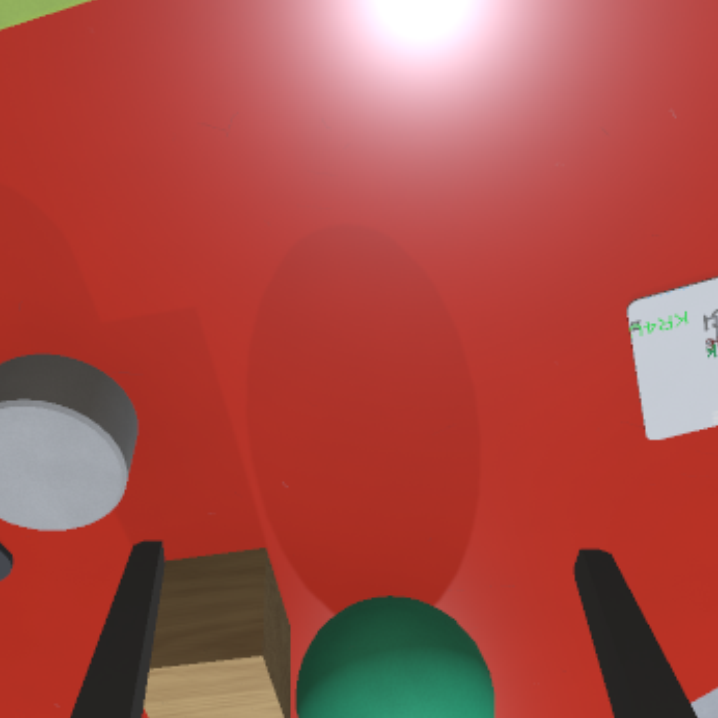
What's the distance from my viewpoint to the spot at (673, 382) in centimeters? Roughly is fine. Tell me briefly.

That's 27 cm.

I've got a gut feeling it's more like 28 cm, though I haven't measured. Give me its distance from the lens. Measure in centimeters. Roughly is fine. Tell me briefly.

The camera is 27 cm from the spot at (673, 382).

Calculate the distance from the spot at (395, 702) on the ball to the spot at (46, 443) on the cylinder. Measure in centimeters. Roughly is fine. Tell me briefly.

Straight line: 13 cm.

